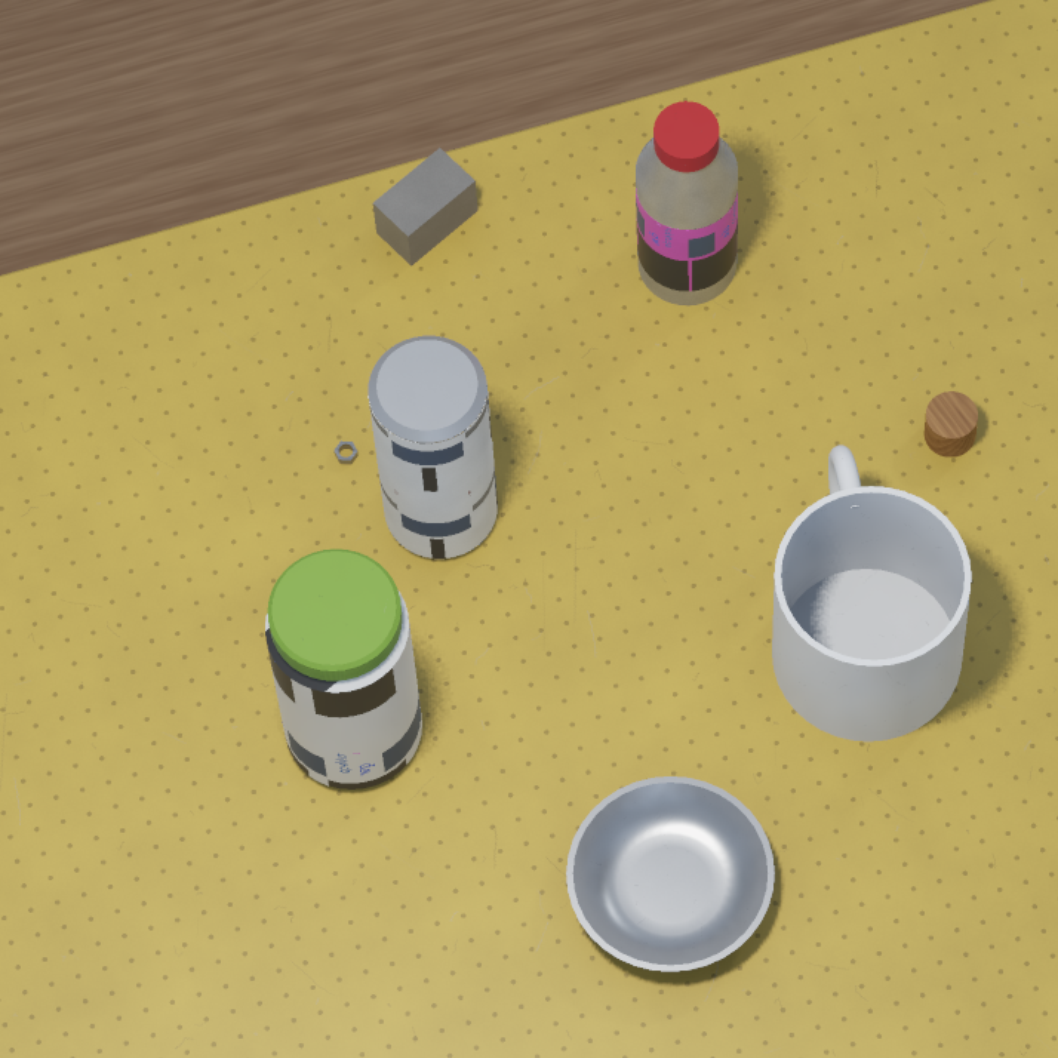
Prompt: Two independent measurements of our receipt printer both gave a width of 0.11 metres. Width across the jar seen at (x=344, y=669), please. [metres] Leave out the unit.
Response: 0.06

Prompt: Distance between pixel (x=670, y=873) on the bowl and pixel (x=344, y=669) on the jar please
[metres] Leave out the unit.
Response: 0.2

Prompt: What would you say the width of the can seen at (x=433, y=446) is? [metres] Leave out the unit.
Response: 0.05

